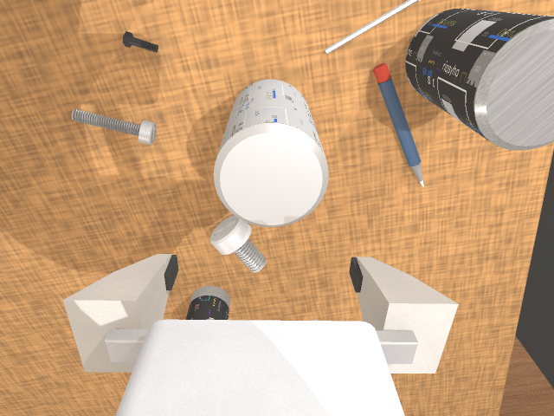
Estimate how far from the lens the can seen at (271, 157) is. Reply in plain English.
It's roughly 0.201 metres from the lens.

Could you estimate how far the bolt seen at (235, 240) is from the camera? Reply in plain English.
0.333 metres from the camera.

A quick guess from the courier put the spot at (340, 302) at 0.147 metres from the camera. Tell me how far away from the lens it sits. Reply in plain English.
Depth: 0.423 metres.

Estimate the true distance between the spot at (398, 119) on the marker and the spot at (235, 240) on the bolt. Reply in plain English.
0.174 metres or so.

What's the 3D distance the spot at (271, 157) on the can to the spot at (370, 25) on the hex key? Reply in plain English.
The distance is about 0.151 metres.

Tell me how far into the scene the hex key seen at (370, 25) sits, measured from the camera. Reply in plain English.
I'd say 0.276 metres.

